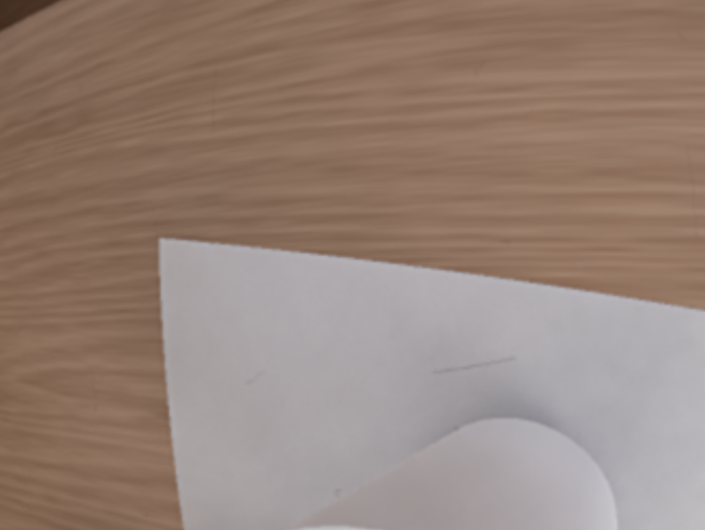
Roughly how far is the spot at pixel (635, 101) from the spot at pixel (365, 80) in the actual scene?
Approximately 3 inches

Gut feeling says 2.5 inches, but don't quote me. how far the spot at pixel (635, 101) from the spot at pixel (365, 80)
Approximately 3 inches

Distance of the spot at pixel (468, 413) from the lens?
Approximately 7.6 inches

